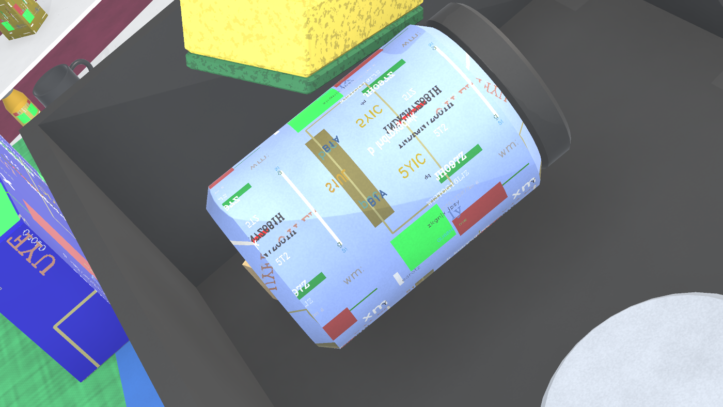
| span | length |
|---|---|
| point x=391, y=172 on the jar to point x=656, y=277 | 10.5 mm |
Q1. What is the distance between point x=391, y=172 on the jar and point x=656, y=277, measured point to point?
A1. I think there's been a mix-up: it looks like 10.5 cm, not 10.5 mm.

